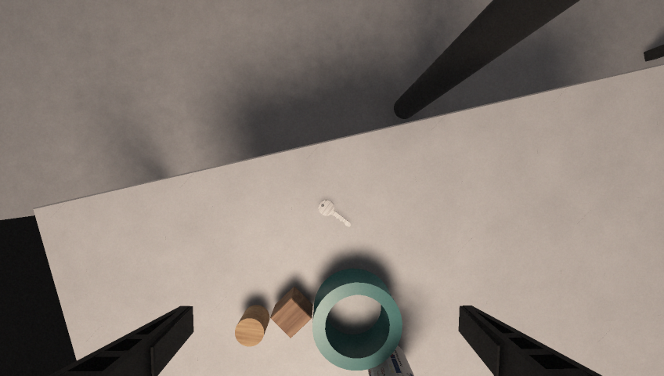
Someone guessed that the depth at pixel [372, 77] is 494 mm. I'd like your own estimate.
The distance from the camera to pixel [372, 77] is 1115 mm.
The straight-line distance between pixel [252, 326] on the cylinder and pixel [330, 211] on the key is 168 mm.
